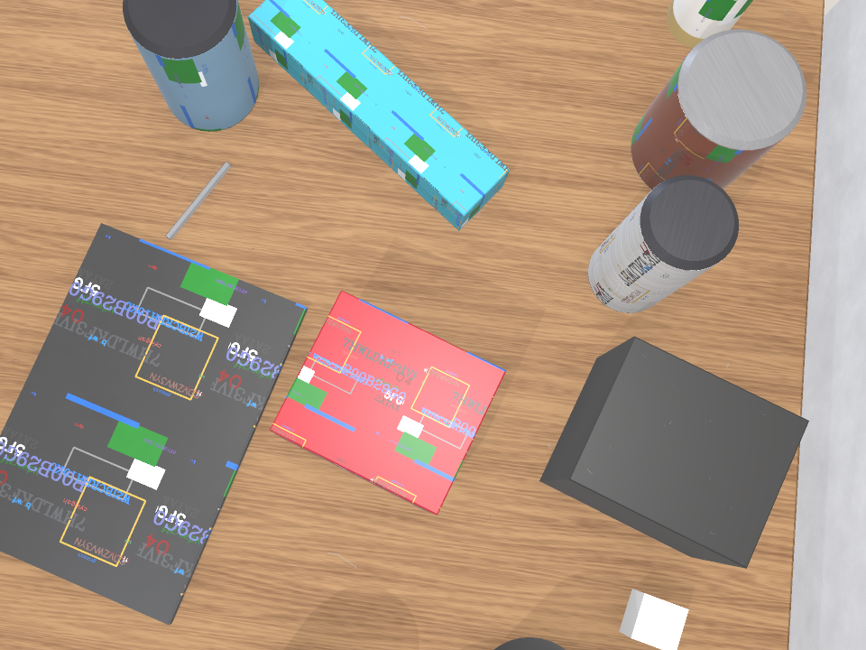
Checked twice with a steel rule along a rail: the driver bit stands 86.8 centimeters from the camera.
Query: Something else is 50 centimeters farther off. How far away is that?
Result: 136.8 centimeters
